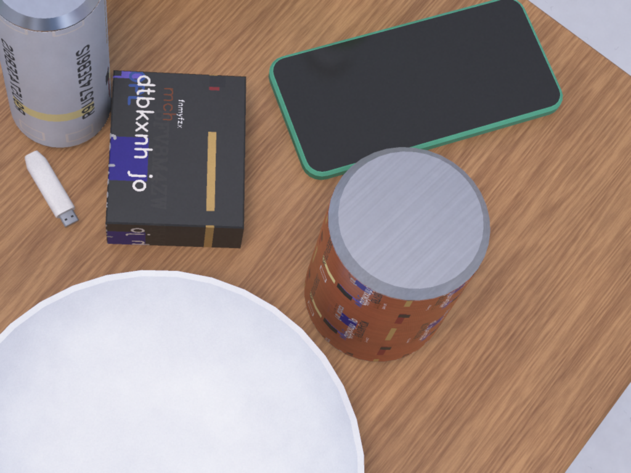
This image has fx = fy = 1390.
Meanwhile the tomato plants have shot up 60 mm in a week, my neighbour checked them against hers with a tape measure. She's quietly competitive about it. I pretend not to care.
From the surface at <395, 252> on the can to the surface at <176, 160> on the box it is 146 mm.
